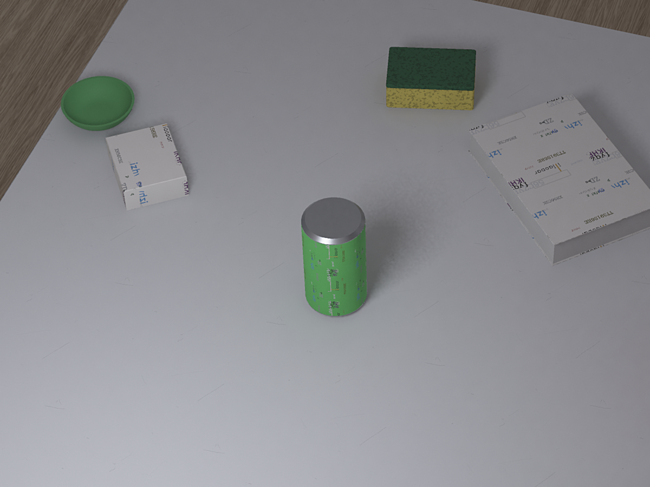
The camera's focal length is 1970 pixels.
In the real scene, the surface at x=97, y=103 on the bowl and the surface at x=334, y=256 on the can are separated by 0.45 meters, point to point.
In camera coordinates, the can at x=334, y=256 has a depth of 2.01 meters.
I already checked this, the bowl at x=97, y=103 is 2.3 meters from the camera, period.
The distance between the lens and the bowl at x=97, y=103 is 2.3 meters.
